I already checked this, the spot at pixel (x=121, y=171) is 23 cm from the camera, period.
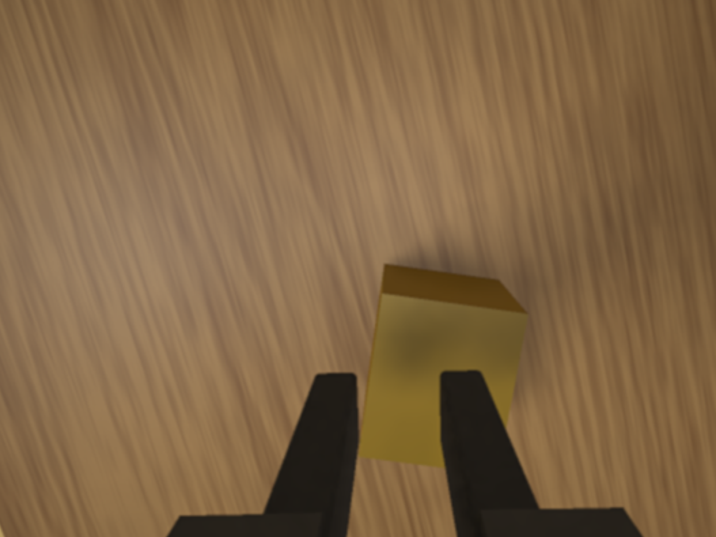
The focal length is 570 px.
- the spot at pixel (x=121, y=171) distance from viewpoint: 23 cm
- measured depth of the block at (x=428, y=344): 18 cm
